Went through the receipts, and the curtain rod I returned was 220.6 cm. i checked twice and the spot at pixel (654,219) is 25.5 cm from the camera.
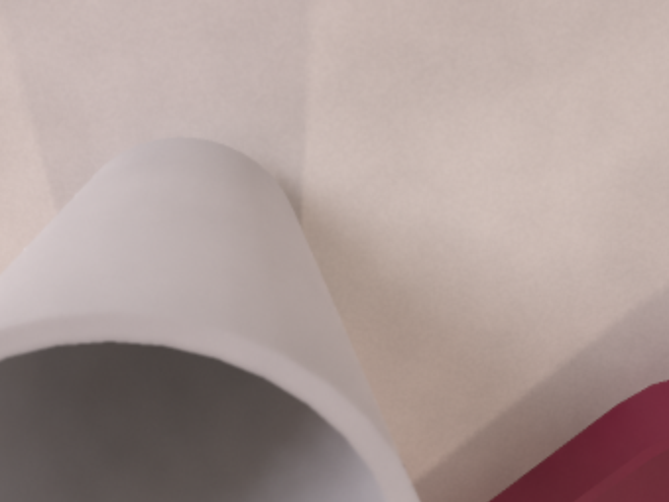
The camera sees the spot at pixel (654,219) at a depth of 25.5 cm.
